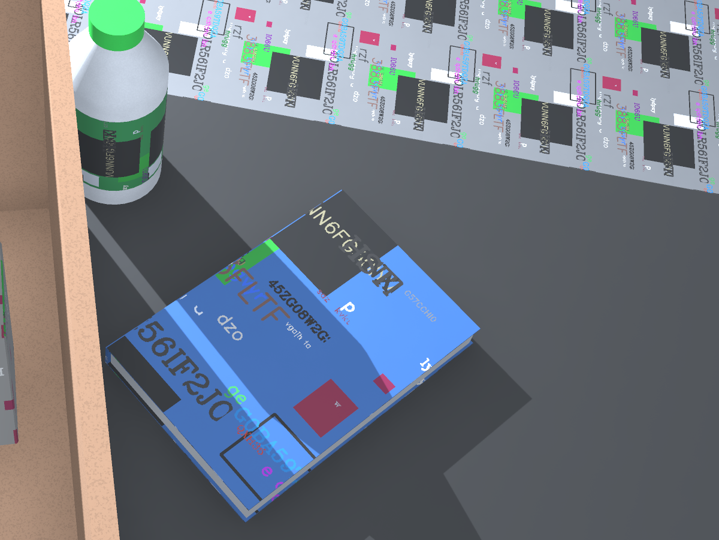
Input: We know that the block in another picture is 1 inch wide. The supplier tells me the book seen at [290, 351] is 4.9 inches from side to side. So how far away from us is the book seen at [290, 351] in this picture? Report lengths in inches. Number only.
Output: 30.4
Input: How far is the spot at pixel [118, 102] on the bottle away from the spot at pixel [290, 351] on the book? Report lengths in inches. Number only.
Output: 6.7
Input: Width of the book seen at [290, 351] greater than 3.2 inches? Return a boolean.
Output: True
